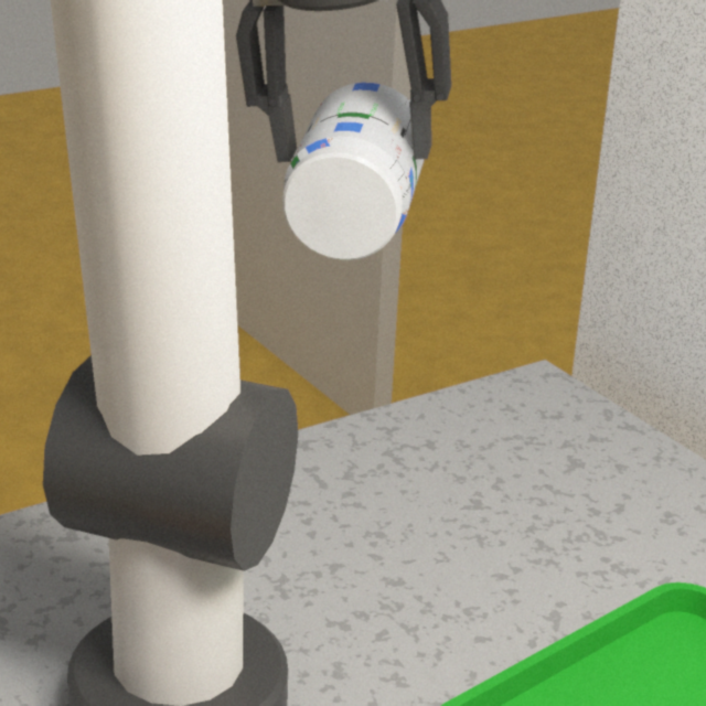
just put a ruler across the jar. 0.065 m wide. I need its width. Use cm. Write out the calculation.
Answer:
Actual size = 6.5 cm, as given
There's nothing to calculate: the width is 6.5 cm.
